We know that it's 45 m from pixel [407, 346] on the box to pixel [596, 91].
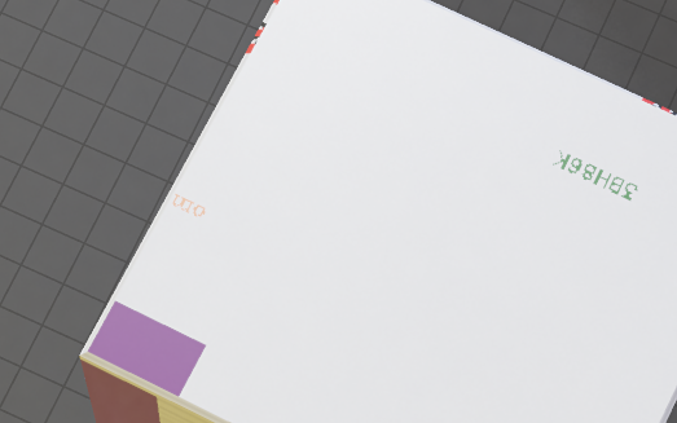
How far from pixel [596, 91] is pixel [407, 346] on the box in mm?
Roughly 45 millimeters. The 45 m figure must have the wrong number or unit.
